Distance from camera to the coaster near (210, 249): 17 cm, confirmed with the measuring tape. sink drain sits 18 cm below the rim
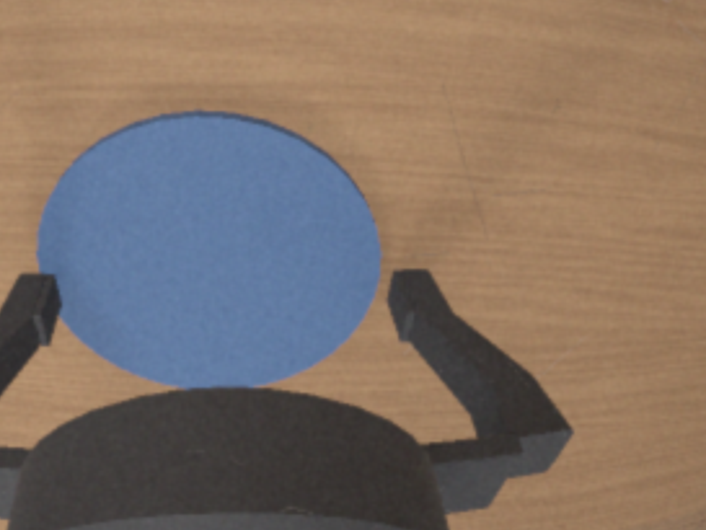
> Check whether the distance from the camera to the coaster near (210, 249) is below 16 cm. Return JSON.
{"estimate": false}
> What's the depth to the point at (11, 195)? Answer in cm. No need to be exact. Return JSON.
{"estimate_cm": 15}
